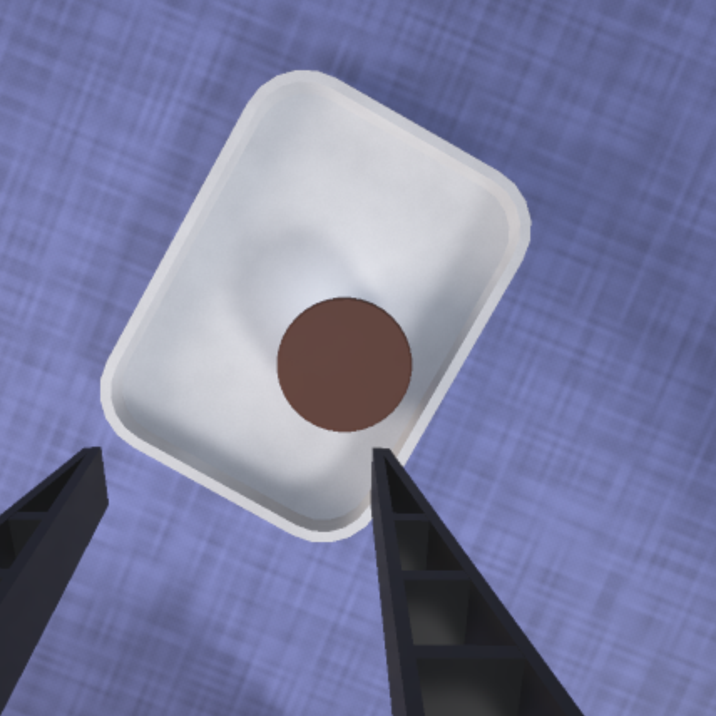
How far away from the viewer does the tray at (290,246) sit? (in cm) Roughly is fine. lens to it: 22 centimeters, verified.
22 centimeters
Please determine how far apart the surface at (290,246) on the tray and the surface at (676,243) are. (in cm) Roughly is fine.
13 centimeters
